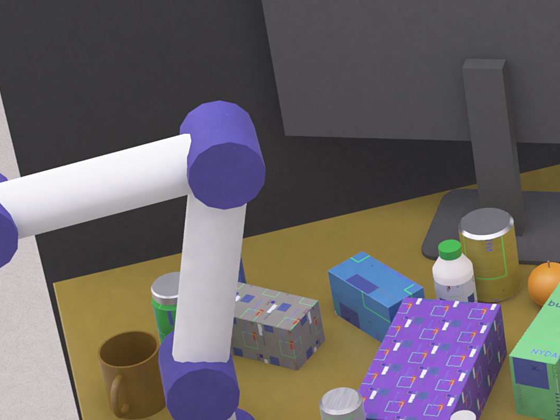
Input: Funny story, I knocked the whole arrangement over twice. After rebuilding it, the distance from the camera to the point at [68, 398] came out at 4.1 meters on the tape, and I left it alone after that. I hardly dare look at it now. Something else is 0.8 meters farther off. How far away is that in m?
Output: 4.9 meters
